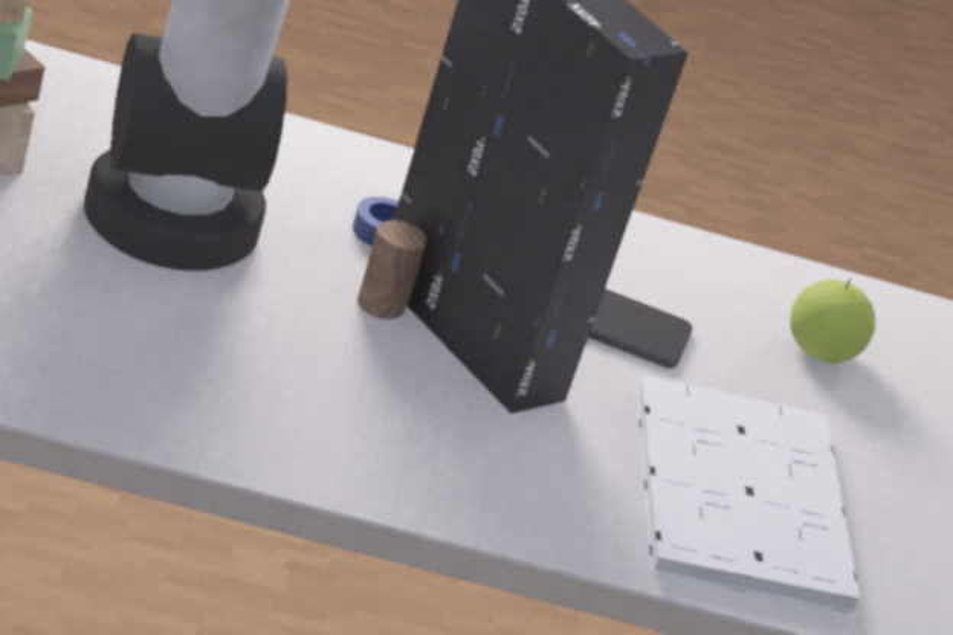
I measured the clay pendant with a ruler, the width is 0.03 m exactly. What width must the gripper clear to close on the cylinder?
0.04 m
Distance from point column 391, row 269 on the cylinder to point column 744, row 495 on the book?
0.32 m
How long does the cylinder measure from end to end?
0.07 m
